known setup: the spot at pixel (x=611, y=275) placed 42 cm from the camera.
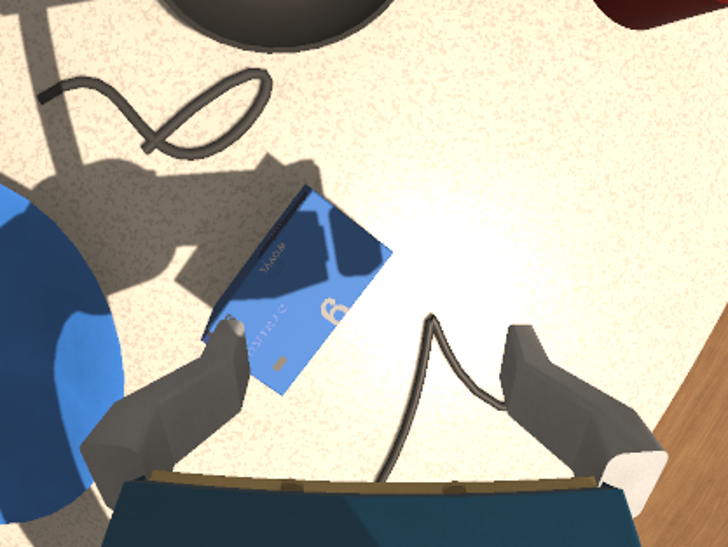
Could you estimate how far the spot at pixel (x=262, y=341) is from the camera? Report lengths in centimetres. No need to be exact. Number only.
31
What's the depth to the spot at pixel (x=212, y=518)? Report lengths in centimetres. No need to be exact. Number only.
13
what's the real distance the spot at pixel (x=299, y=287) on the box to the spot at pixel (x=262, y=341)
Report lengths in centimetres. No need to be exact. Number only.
3
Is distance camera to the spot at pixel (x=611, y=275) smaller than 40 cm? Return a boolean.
false
